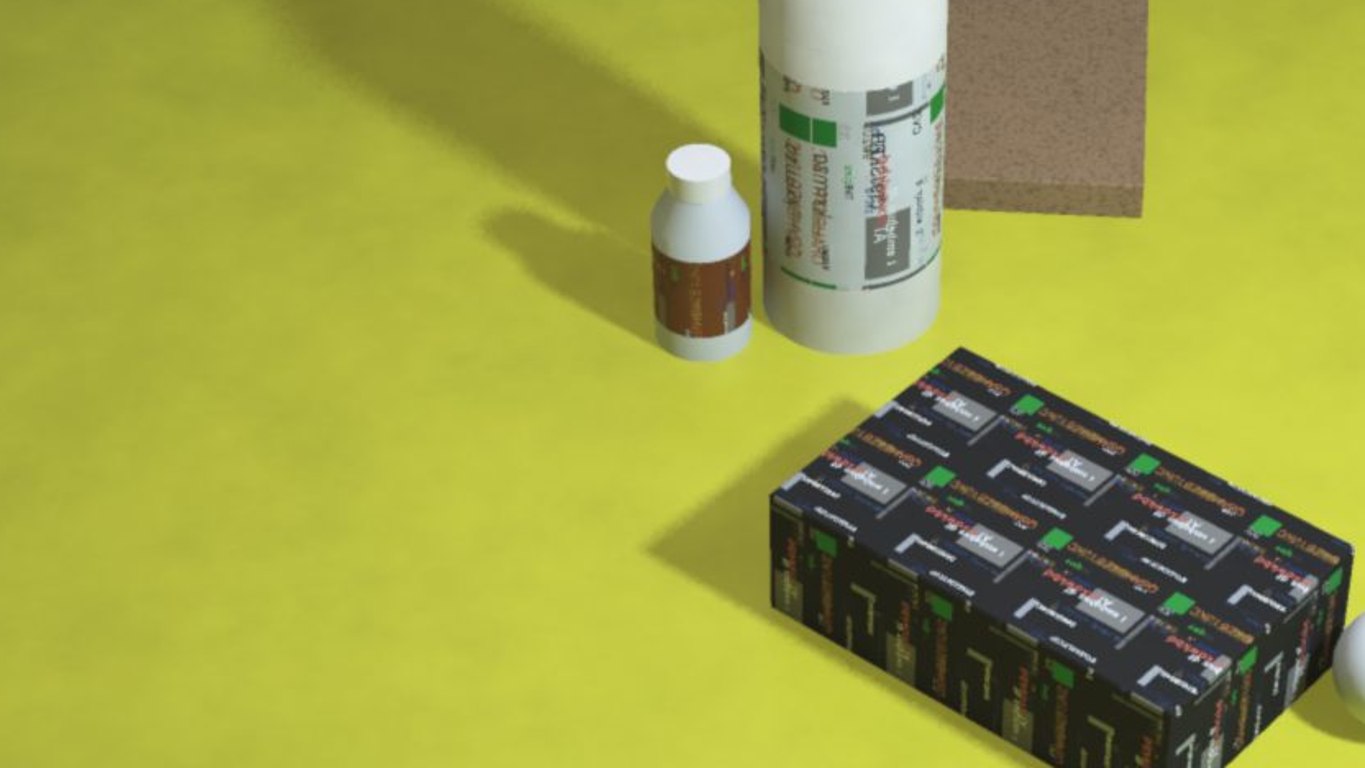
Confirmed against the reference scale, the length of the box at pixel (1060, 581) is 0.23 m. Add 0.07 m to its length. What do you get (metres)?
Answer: It works out to 0.3 m.
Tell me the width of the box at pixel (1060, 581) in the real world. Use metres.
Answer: 0.15 m
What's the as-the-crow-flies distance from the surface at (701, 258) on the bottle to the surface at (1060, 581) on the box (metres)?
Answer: I get 0.28 m.
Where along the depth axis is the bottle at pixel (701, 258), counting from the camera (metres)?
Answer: 1.68 m.
